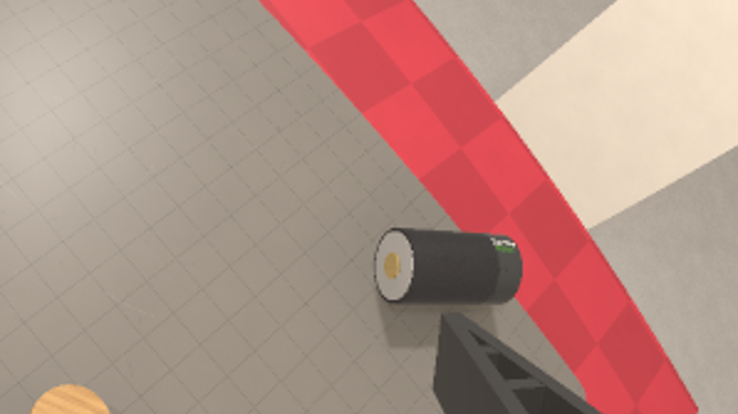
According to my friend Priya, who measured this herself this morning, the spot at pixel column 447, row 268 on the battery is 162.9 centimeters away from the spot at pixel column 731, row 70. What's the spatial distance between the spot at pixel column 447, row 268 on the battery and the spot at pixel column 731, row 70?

162.9 centimeters, as you mentioned.

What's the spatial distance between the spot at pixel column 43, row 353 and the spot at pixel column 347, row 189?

Straight line: 21.4 centimeters.

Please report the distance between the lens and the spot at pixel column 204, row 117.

45.1 centimeters.

